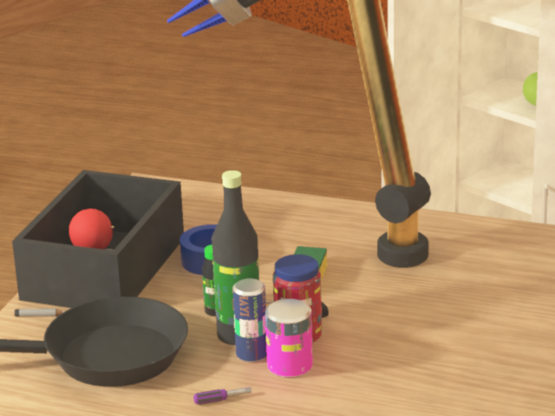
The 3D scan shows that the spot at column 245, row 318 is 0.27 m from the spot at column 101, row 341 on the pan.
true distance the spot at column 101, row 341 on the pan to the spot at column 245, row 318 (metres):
0.27
